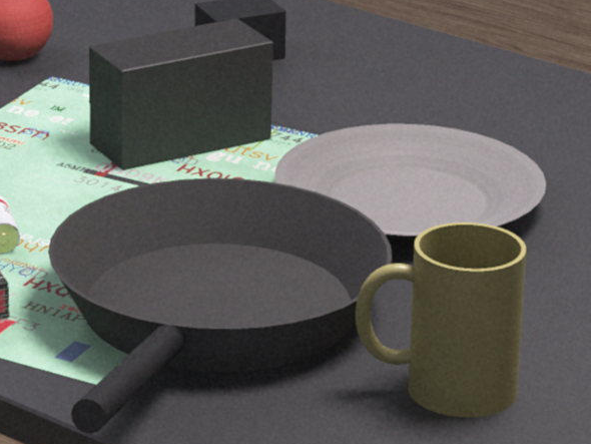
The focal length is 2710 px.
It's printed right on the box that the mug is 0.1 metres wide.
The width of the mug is 0.1 metres.
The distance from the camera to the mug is 1.6 metres.
